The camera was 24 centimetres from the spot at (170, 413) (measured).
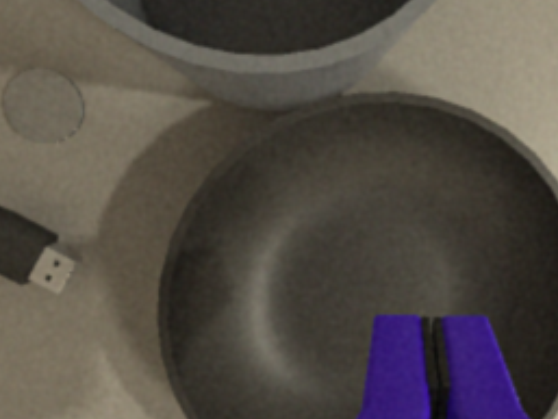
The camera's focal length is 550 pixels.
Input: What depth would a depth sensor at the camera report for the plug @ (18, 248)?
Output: About 21.9 centimetres
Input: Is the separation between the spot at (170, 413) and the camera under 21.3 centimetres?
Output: No
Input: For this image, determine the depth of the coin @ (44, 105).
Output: About 22.6 centimetres
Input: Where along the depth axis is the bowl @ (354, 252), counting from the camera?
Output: About 22.5 centimetres
